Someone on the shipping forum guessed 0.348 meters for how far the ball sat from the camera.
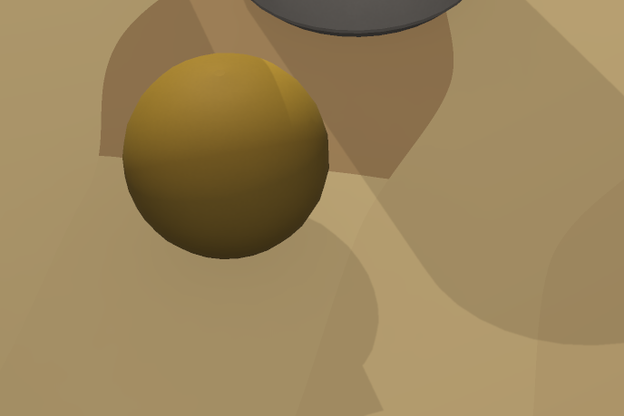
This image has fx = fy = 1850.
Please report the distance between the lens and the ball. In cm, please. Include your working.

Physical span ~ 4.3 cm
Edge pixels: (122, 155), (327, 155)
Span in the image = 327 - 122 = 205 px
Depth = focal length * physical span / span in the image = 1850 * 4.3 / 205 = 38.8 cm
